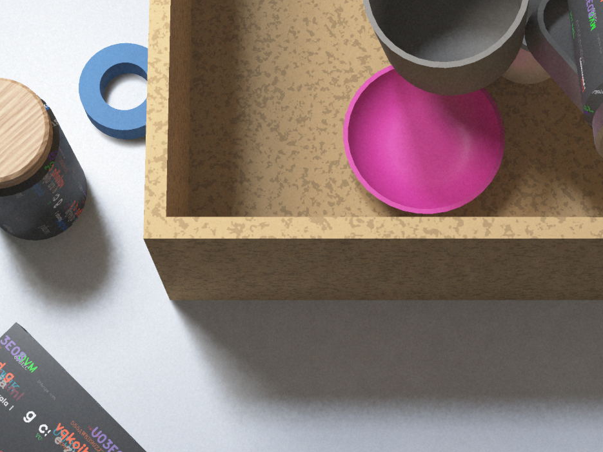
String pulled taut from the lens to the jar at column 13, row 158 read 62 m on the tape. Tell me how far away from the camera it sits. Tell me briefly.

62 m can't be right. It looks like about 62 centimetres.

